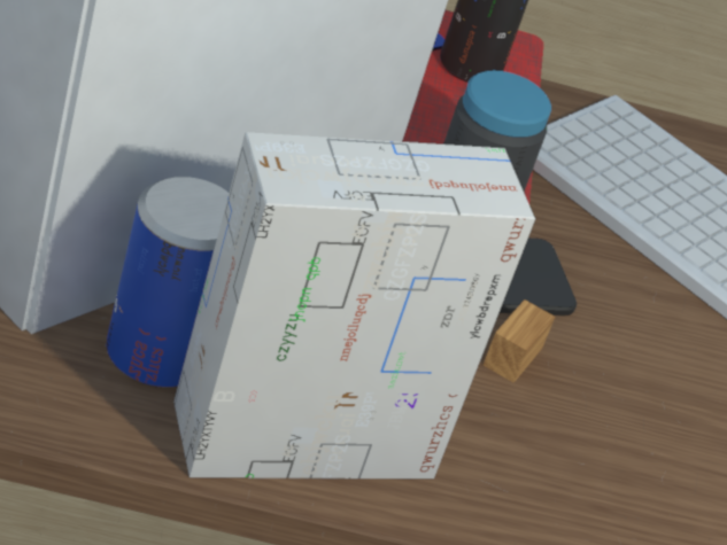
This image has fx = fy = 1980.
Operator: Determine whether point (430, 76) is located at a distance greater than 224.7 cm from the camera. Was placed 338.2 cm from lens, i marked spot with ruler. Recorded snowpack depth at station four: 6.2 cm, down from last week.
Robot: yes
